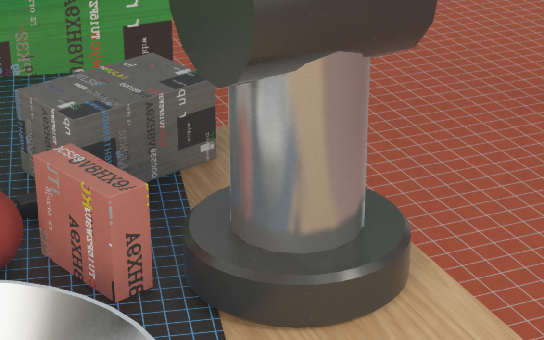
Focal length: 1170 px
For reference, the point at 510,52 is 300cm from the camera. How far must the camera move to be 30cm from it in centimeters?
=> 270cm.
